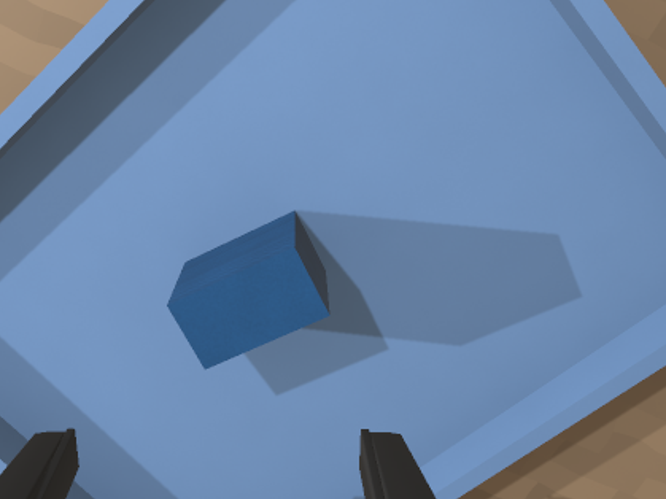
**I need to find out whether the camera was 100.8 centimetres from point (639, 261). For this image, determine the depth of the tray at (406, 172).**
about 21.9 centimetres

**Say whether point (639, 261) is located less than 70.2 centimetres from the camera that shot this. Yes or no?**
yes

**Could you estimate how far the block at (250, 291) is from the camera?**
about 19.3 centimetres

